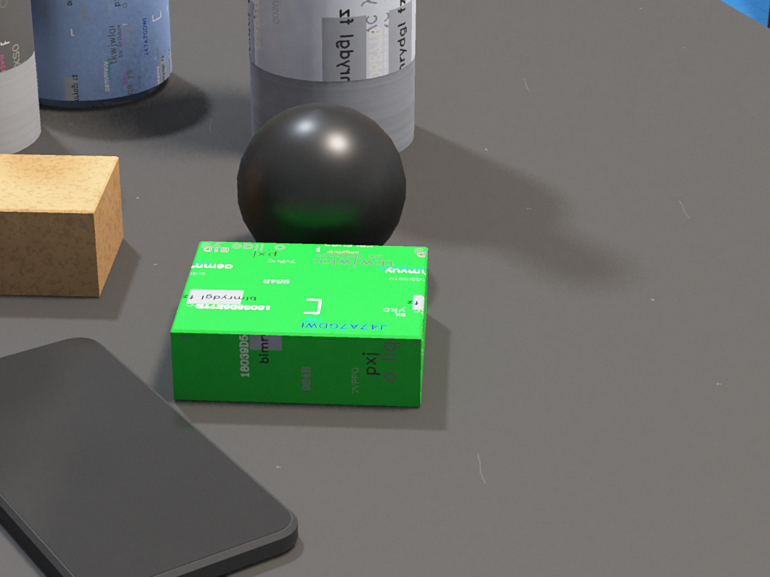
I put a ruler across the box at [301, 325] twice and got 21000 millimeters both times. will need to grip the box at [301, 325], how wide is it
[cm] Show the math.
21000 millimeters can't be right, so I'll go by the picture.
Depth ≈ 65.0 cm
Edge pixels: (174, 320), (425, 327)
Apparent size = sqrt((425 - 174)^2 + (327 - 320)^2) = 251 px
Focal length ≈ 1890 px
Physical size = depth * apparent size / focal length = 65.0 * 251 / 1890 = 8.6 cm
